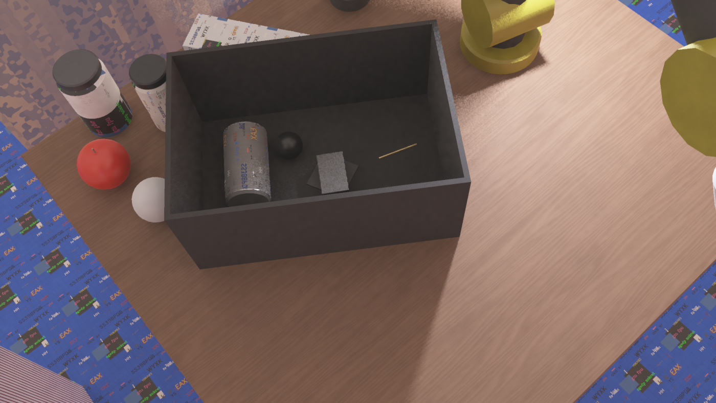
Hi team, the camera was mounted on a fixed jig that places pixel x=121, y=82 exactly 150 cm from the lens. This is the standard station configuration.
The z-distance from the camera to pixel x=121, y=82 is 150 cm.
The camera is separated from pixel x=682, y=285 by 92.8 cm.
